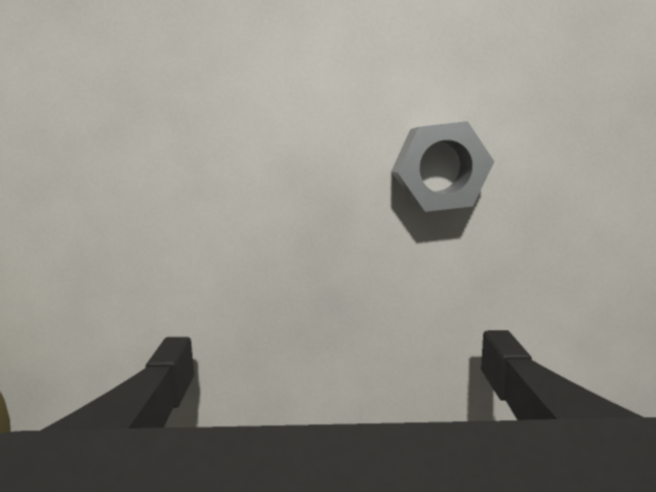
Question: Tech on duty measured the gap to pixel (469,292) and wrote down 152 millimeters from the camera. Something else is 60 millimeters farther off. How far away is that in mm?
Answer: Going by the figure you gave, it's 212 millimeters.

